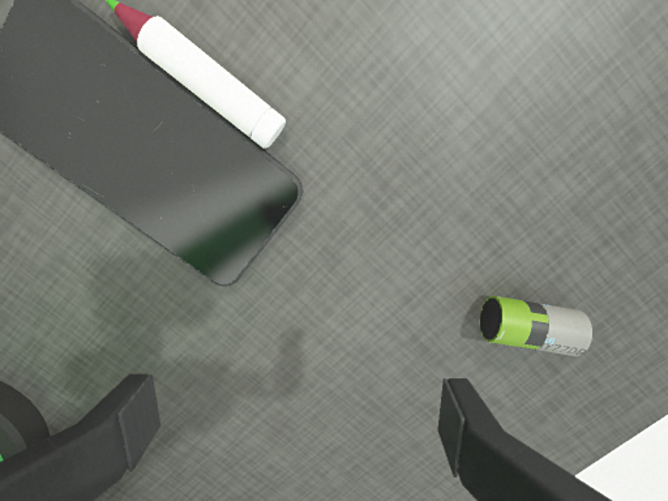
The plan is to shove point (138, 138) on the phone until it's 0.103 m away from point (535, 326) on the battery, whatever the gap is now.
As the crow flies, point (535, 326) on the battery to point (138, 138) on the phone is 0.226 m.
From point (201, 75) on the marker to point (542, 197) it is 0.183 m.
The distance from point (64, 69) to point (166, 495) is 0.276 m.
